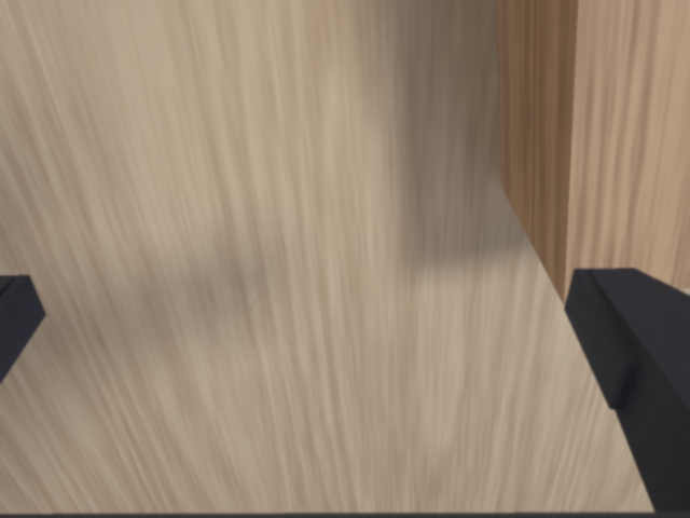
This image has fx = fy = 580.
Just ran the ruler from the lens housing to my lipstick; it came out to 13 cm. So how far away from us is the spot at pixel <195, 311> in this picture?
28 cm
